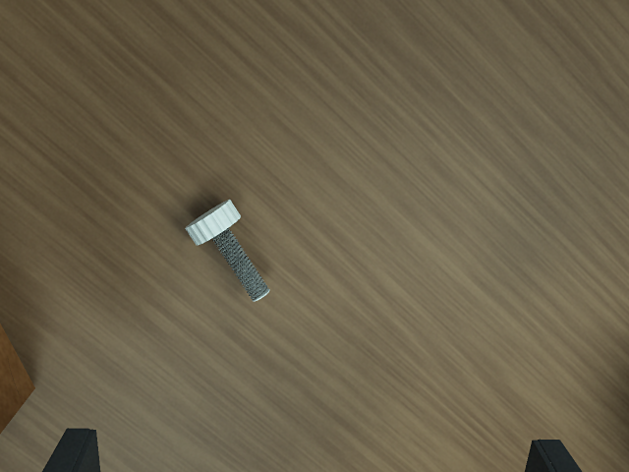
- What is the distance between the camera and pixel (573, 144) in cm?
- 18.4 centimeters
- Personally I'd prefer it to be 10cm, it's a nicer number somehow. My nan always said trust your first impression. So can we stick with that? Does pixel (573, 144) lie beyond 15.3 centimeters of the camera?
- yes
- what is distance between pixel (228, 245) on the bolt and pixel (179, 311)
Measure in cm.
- 2.6 centimeters
